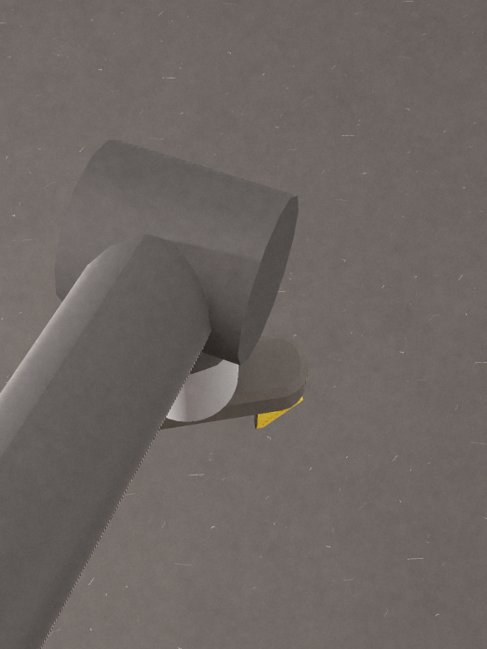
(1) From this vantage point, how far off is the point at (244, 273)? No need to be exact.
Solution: Depth: 18 in.
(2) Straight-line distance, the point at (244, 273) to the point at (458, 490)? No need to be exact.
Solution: Looks like 22 in.
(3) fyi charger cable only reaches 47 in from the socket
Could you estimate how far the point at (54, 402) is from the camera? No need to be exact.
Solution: That's 16 in.
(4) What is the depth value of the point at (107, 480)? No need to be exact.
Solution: The camera is 16 in from the point at (107, 480).
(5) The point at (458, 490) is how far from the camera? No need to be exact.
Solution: Around 38 in.
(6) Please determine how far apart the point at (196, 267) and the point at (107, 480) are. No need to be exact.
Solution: approx 4 in
